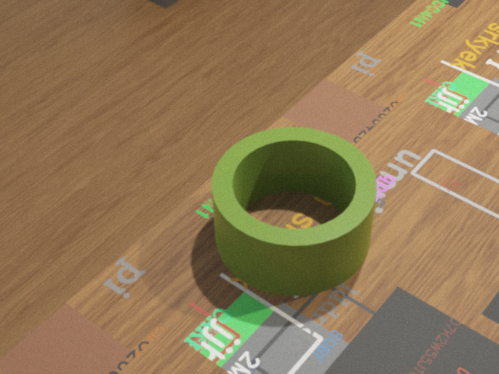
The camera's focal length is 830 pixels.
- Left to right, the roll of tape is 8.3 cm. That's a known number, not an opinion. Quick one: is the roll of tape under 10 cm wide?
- Yep.
